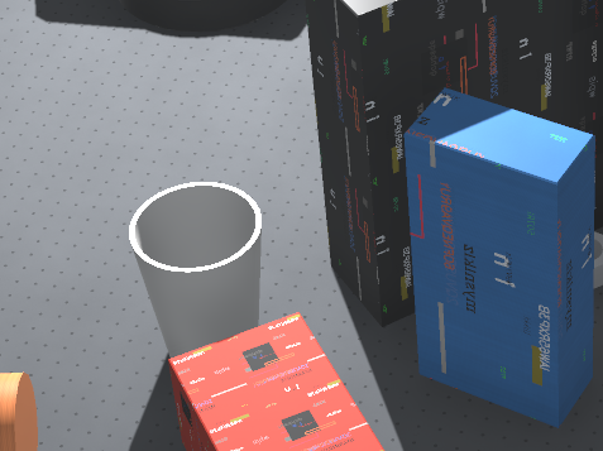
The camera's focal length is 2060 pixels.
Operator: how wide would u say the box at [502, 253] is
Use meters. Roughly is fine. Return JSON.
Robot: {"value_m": 0.1}
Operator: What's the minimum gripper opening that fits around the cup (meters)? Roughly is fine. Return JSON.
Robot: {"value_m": 0.07}
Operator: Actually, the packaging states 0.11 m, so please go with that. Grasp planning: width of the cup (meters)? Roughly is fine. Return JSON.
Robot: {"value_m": 0.11}
